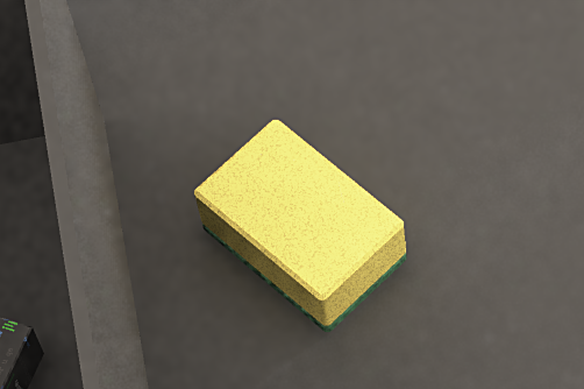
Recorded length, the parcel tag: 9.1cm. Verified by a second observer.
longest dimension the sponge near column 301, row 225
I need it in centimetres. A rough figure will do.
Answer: 9cm.
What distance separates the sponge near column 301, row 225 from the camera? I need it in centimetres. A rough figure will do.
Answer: 103cm.
